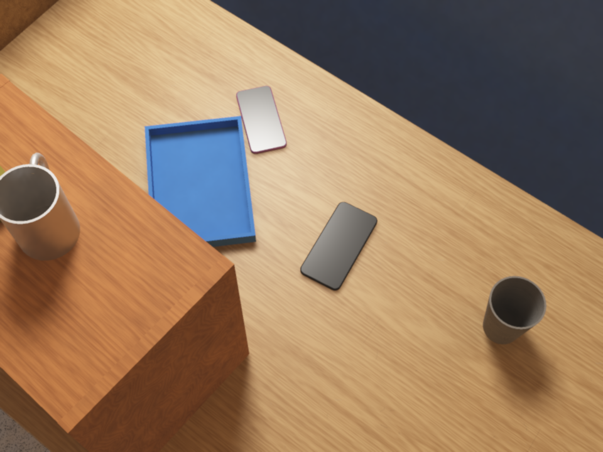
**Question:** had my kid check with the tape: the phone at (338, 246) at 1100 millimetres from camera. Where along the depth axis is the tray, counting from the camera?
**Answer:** 1151 millimetres.

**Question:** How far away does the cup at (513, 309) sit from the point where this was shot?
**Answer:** 1051 millimetres.

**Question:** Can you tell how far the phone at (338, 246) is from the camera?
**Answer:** 1100 millimetres.

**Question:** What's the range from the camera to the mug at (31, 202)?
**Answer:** 793 millimetres.

